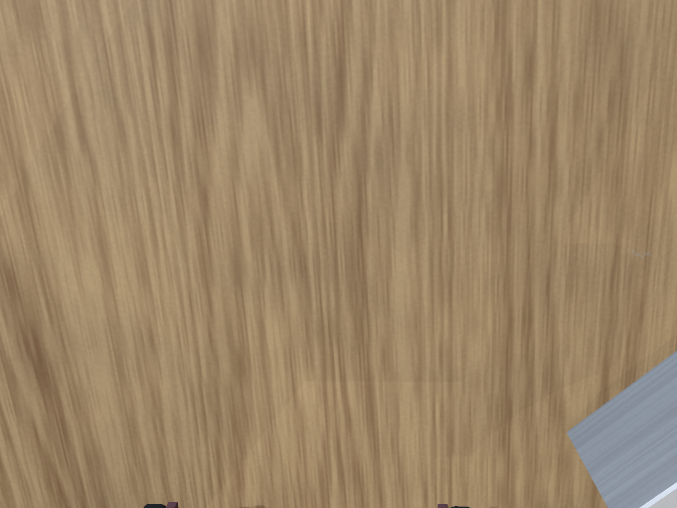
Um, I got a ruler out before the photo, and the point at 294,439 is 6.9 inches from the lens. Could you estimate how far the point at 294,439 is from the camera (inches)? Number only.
6.9
